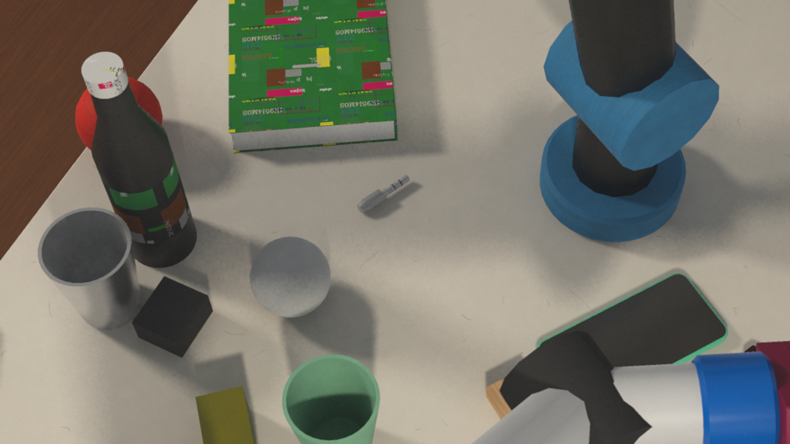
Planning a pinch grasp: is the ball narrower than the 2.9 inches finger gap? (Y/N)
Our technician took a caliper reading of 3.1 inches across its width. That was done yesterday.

N

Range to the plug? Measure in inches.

In camera coordinates, the plug has a depth of 51.8 inches.

